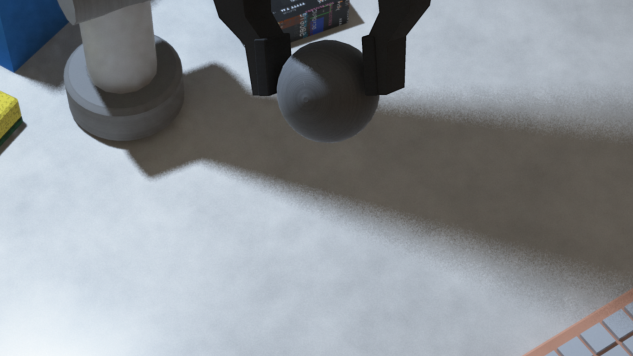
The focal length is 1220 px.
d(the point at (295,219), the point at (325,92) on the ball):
36.6 cm
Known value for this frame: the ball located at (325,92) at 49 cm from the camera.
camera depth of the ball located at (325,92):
49 cm
